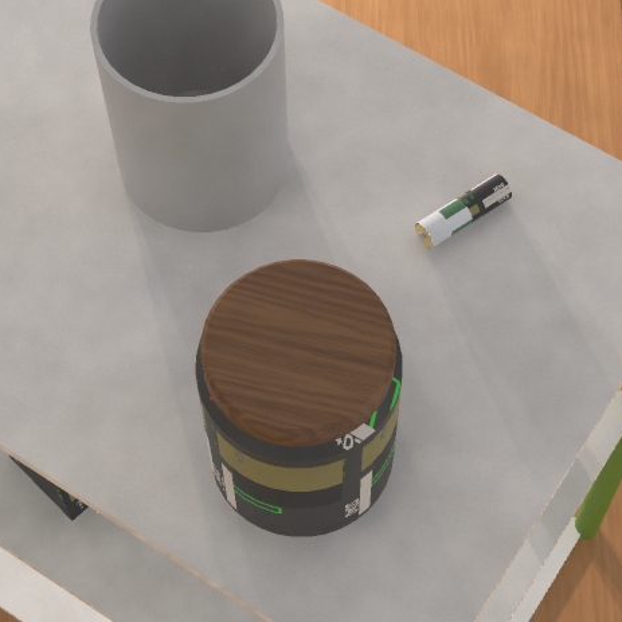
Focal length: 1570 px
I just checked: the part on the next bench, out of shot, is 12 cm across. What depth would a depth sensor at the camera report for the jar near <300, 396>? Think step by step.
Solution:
Physical size ~ 8.0 cm
Edge pixels: (203, 414), (400, 381)
Size in the image = sqrt((400 - 203)**2 + (414 - 381)**2) = 200 px
Depth = focal length * physical size / size in the image = 1570 * 8.0 / 200 = 62.8 cm
